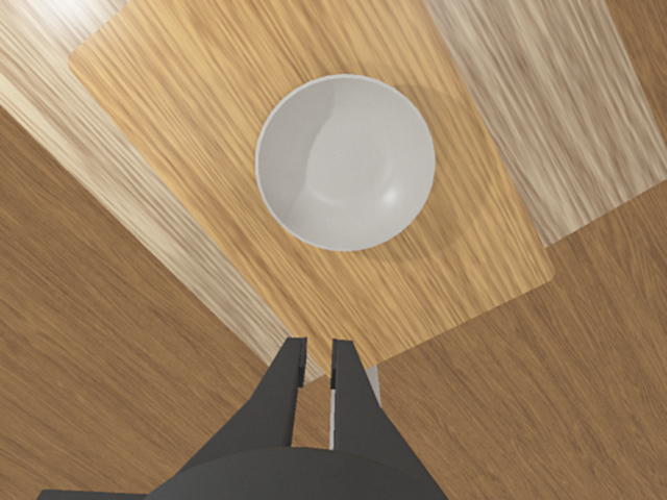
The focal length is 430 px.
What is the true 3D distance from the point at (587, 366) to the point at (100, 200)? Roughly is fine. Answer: About 189 centimetres
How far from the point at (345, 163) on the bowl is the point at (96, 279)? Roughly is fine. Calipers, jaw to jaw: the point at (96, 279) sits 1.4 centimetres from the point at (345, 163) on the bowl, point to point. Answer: It looks closer to 149 centimetres, so I'd double-check that 1.4 centimetres.
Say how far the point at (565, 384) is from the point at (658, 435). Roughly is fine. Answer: About 56 centimetres
